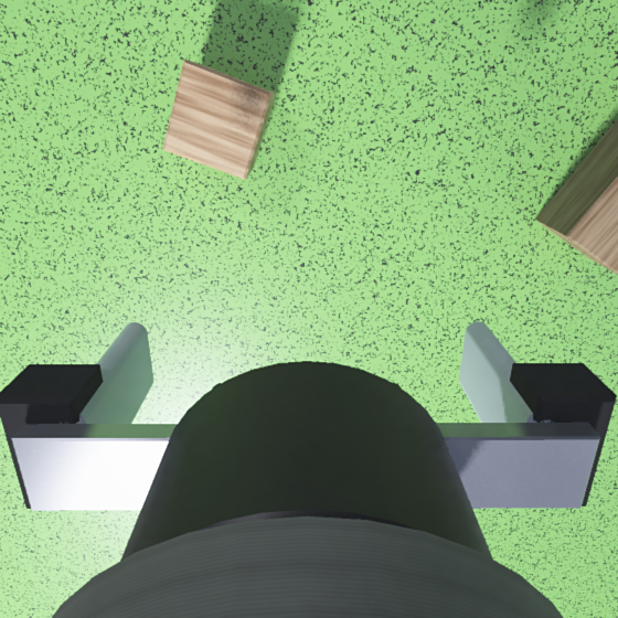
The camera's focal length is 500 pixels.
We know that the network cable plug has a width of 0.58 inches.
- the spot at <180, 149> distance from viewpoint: 8.6 inches.
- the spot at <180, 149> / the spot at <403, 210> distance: 4.6 inches.
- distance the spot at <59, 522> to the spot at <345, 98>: 13.1 inches.
